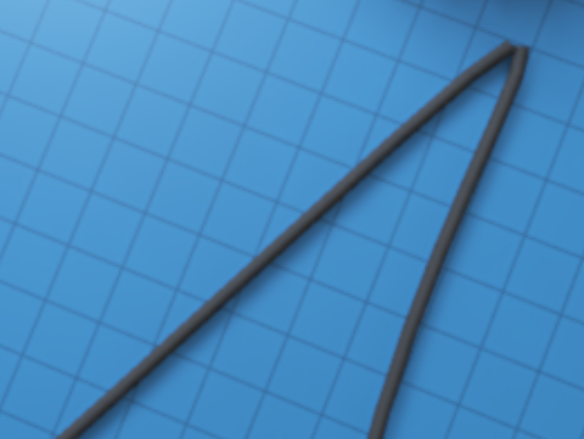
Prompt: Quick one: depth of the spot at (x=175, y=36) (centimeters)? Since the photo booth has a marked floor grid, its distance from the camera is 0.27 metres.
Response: 27

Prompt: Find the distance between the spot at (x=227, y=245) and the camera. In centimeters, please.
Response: 26.3

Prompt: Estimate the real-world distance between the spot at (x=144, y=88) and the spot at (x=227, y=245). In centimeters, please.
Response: 4.9

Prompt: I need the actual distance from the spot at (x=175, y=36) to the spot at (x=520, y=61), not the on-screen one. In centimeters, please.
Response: 9.3

